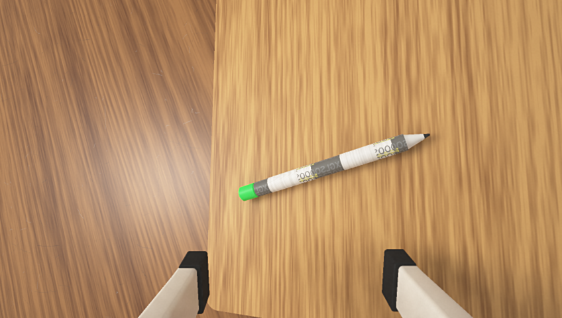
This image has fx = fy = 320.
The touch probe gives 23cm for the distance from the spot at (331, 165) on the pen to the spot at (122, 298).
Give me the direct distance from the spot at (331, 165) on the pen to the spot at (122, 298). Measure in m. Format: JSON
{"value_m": 0.23}

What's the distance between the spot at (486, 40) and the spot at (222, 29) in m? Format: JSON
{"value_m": 0.205}

